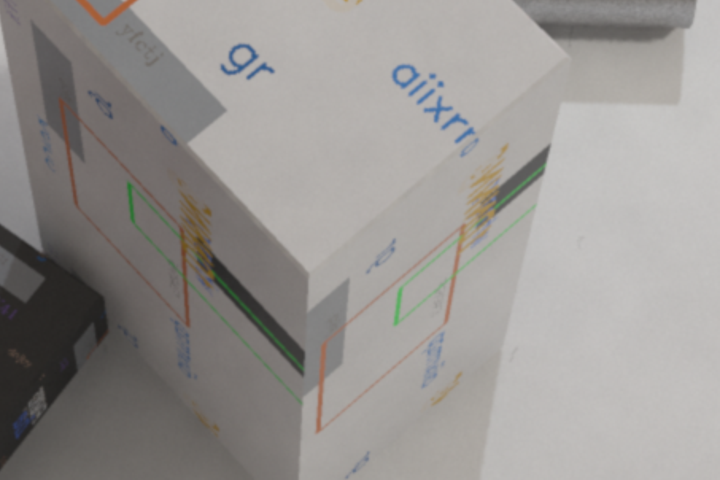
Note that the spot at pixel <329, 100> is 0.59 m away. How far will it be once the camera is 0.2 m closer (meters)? 0.39 m
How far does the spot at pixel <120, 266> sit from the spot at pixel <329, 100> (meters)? about 0.129 m
